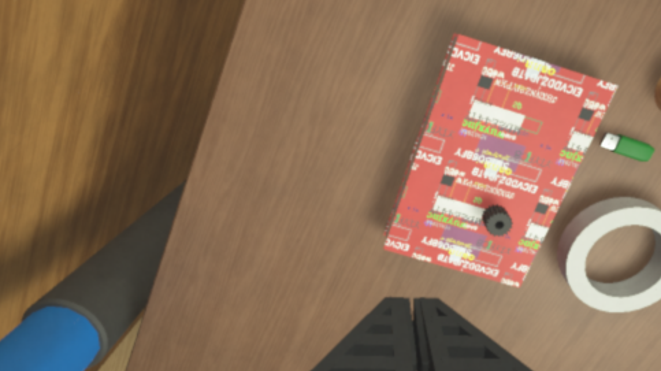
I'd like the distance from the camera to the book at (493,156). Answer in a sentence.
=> The book at (493,156) sits 36.4 cm from the camera.
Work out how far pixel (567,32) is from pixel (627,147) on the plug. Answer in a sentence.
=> Pixel (627,147) on the plug and pixel (567,32) are 11.3 cm apart.
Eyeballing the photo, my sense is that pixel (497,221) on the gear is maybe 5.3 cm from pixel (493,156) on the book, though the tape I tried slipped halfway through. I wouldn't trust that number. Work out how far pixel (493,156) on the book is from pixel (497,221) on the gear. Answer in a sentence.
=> Pixel (493,156) on the book and pixel (497,221) on the gear are 5.4 cm apart.
